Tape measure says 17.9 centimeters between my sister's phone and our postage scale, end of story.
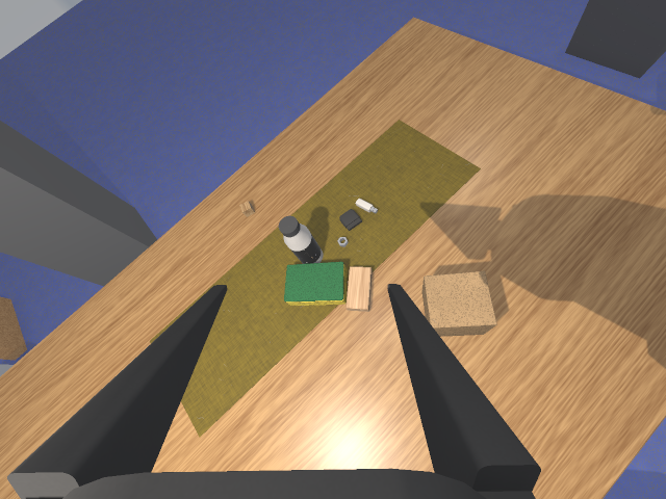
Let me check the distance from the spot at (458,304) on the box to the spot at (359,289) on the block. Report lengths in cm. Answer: Somewhere around 15.9 centimeters.
